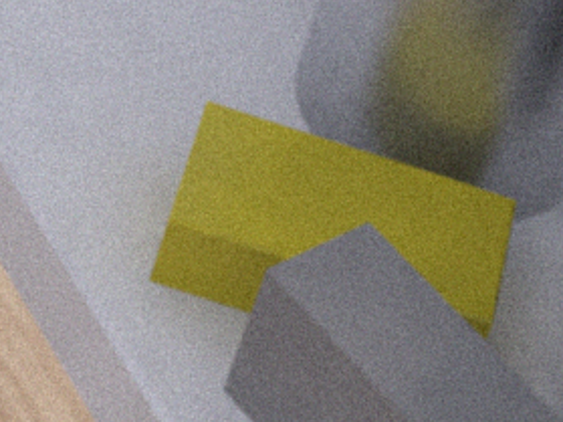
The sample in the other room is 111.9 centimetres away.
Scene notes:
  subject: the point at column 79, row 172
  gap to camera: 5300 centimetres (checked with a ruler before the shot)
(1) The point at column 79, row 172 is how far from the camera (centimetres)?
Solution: 5300 centimetres can't be right. It looks like about 68.8 centimetres.
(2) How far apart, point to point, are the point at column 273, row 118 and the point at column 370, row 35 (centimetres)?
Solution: ~4.6 centimetres
